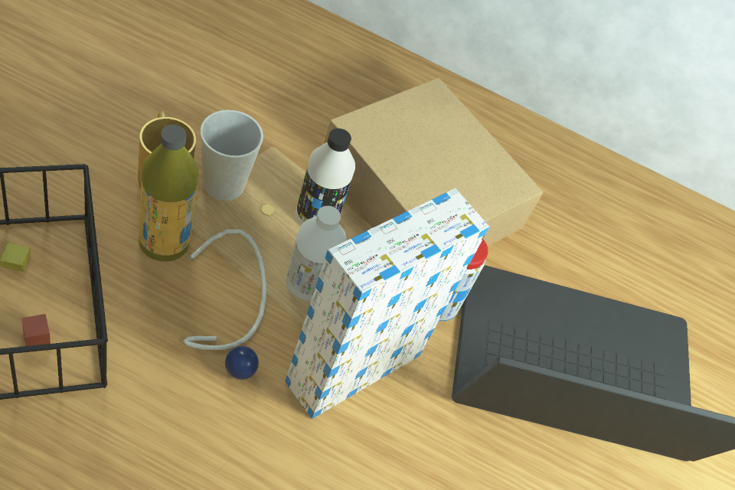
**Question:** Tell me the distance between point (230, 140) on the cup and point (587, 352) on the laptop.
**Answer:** I get 593 mm.

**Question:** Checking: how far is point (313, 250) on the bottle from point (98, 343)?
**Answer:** About 297 mm, straight-line.

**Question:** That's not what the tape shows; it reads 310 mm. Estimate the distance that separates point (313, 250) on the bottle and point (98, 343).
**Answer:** Straight line: 310 mm.

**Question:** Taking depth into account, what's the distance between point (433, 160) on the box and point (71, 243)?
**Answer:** Straight line: 545 mm.

